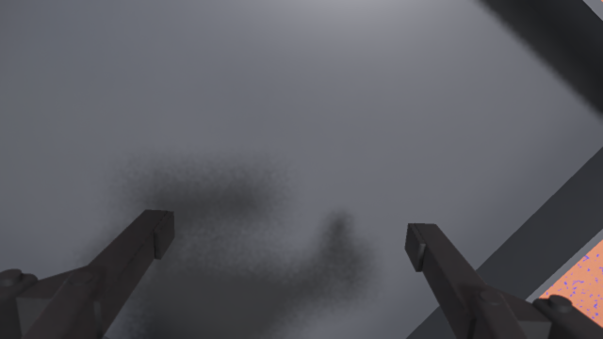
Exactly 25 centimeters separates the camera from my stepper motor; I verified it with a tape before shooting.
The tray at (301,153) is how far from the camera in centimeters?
22.6 centimeters
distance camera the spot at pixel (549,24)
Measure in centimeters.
20.8 centimeters
